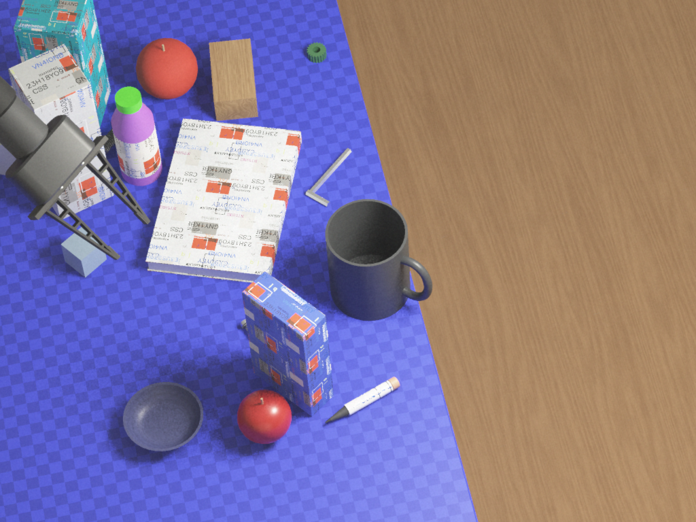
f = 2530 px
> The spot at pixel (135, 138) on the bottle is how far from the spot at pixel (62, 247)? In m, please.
0.15m
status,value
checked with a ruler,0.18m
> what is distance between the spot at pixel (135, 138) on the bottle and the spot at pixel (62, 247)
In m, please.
0.18m
